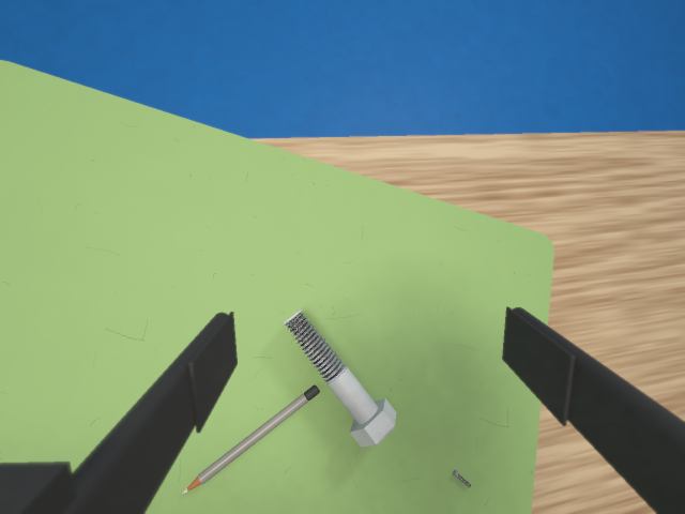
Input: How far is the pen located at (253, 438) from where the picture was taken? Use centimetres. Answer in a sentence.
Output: The distance between the lens and the pen located at (253, 438) is 26.1cm.
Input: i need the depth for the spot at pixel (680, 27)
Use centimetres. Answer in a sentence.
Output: The distance between the lens and the spot at pixel (680, 27) is 177.1cm.
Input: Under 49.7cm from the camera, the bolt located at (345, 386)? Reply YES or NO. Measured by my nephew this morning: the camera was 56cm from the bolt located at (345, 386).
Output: NO
